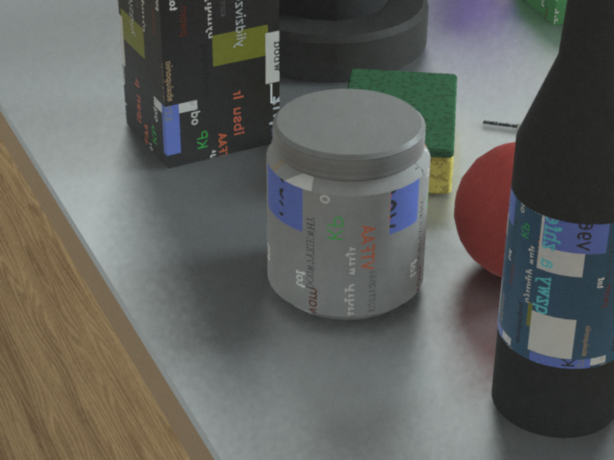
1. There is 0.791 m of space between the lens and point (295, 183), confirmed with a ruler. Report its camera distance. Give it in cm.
Depth: 79.1cm.
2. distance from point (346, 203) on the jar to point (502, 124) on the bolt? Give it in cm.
29.9cm
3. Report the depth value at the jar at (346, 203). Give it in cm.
The camera is 78.3cm from the jar at (346, 203).
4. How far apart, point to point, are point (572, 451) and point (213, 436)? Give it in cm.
It comes to 19cm.
